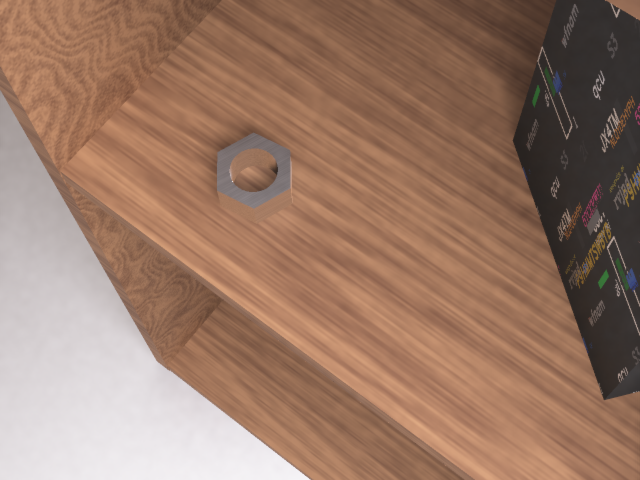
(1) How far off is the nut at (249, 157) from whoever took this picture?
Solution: 38.8 cm
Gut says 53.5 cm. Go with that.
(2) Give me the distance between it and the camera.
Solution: 38.8 cm
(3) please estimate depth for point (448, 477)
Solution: 60.9 cm
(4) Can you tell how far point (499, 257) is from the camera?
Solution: 37.9 cm
